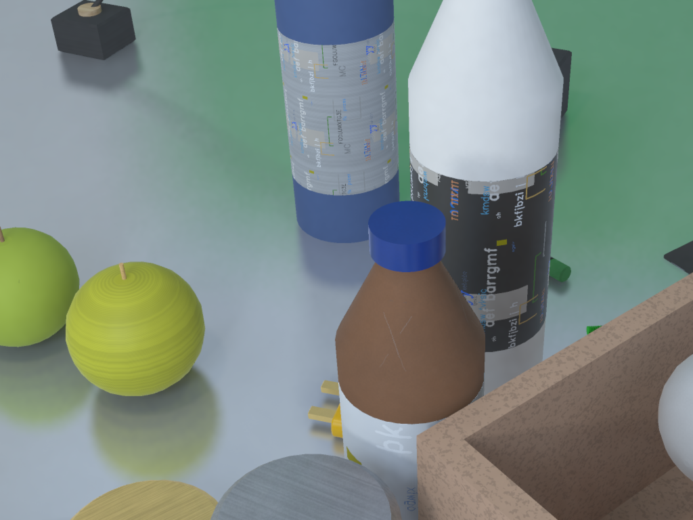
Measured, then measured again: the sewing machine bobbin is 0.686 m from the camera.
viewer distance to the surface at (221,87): 0.933 m
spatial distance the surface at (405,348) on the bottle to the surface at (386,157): 0.313 m
